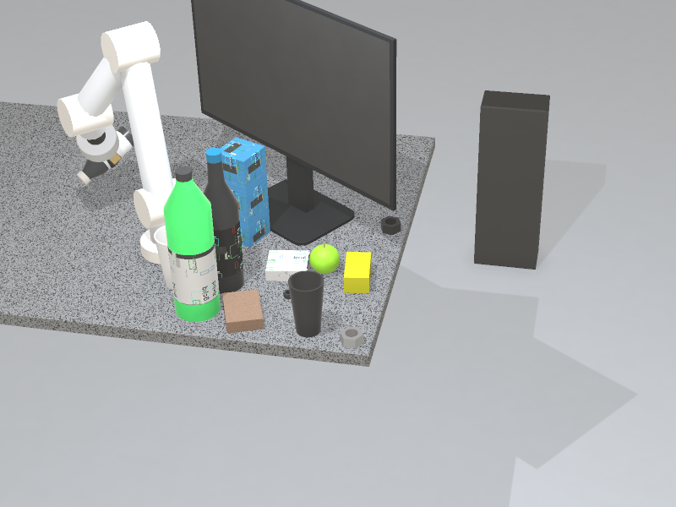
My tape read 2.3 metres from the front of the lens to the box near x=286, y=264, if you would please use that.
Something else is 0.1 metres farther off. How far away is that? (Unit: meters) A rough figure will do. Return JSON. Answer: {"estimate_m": 2.4}
